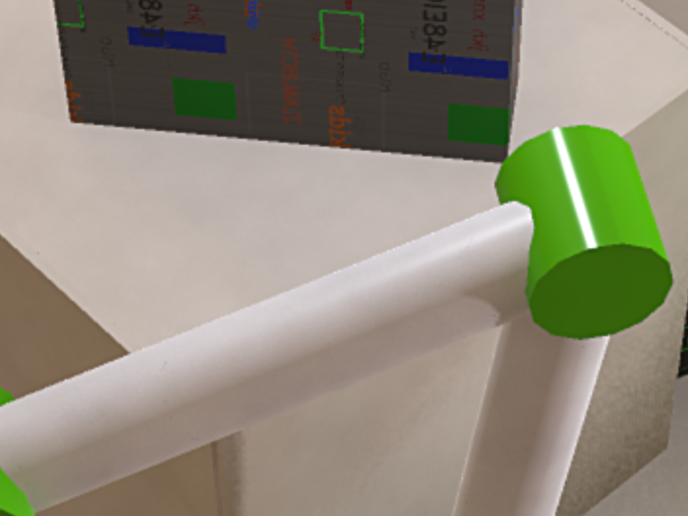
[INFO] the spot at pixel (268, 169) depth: 1200 millimeters.
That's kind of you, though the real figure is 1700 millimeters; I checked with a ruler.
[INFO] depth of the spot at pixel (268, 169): 1700 millimeters.
